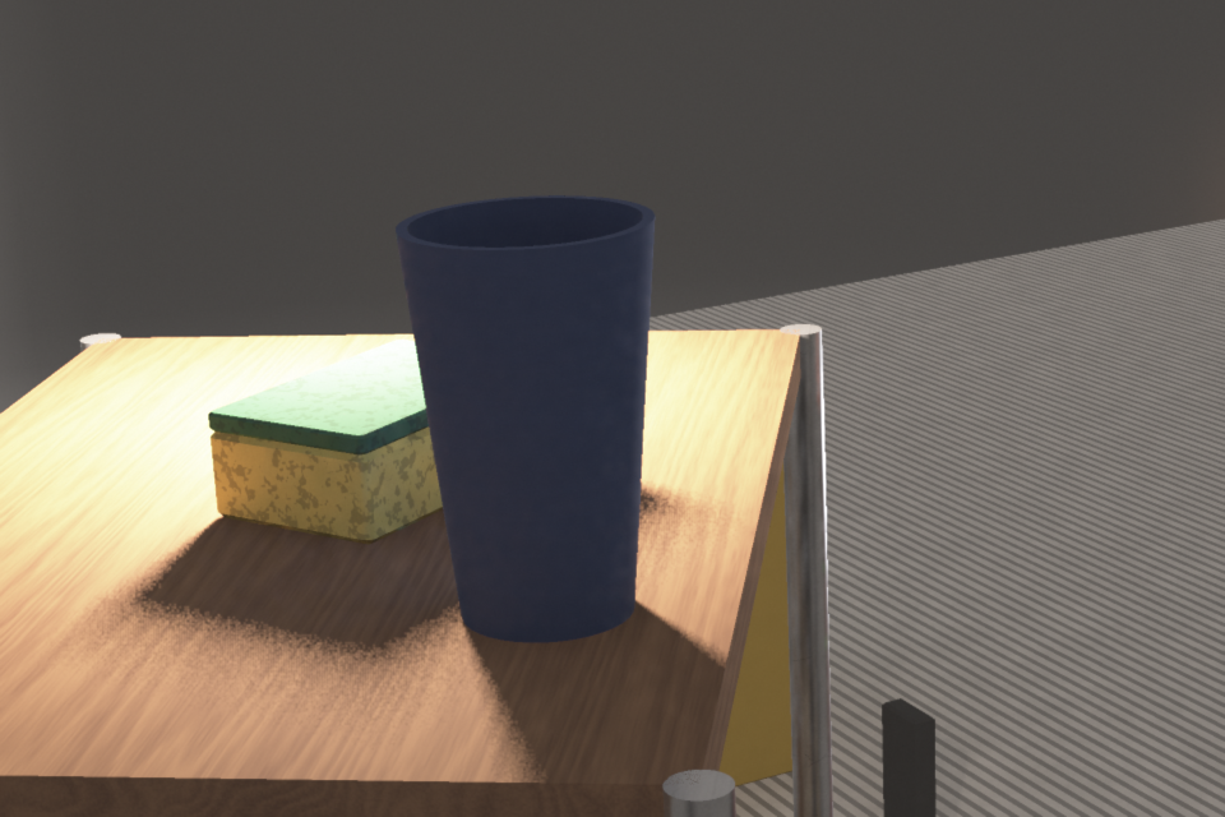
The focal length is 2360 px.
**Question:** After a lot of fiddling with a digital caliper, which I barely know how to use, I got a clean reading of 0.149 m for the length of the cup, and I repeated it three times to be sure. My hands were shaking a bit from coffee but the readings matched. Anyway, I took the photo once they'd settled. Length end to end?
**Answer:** 0.149 m

